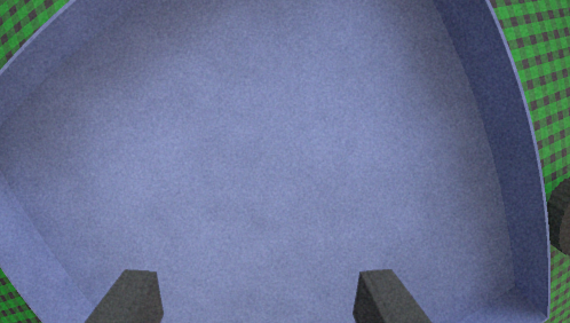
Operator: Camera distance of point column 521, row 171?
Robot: 0.15 metres
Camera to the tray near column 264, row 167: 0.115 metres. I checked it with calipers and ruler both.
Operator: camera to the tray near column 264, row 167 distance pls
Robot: 0.115 metres
